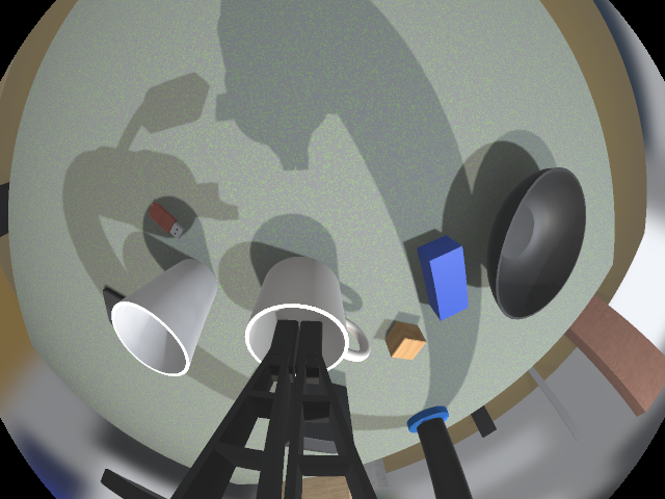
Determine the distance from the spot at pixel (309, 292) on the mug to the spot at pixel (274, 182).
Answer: Roughly 97 mm.
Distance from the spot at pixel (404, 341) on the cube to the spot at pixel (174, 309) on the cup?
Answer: About 218 mm, straight-line.
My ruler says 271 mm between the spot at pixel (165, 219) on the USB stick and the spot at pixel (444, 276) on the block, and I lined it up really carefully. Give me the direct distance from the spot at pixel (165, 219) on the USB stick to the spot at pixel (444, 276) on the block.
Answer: 271 mm, going by the figure you gave.
